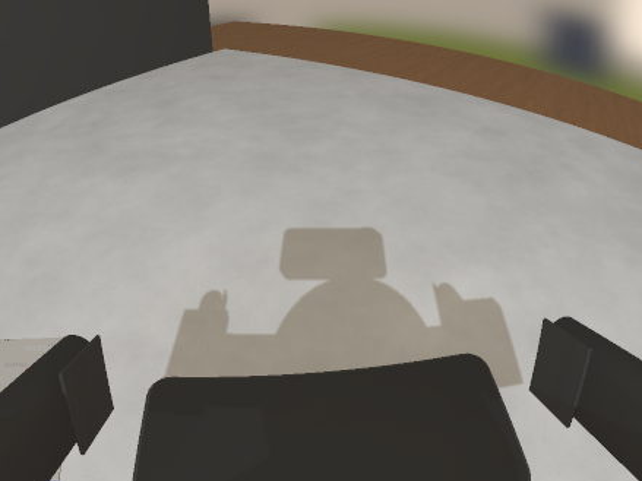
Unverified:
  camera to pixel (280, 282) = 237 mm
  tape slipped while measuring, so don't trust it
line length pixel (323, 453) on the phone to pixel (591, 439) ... 117 mm
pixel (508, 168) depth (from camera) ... 326 mm
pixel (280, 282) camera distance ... 220 mm
